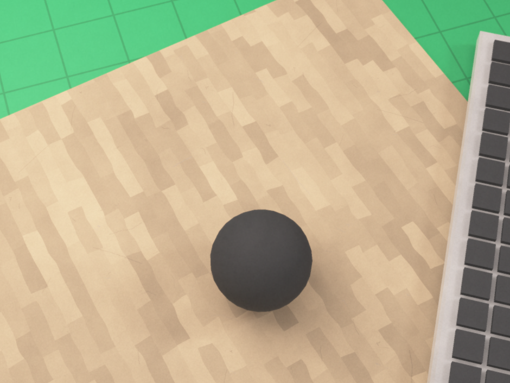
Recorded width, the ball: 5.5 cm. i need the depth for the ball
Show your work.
Physical size = 5.5 cm (given)
Opposite edges: (210, 260), (312, 260)
Size in the image = 312 - 210 = 102 px
Focal length ~ 860 px
Depth = focal length * physical size / size in the image = 860 * 5.5 / 102 = 46.4 cm
